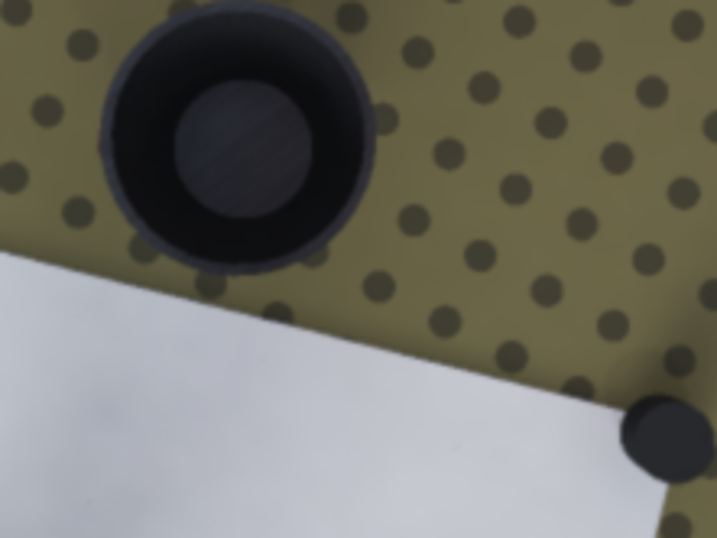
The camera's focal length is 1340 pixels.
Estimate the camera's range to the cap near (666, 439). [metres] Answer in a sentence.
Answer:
It's 0.434m away.
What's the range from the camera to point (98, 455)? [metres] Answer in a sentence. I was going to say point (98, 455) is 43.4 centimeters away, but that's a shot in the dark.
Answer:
It's about 0.439m away.
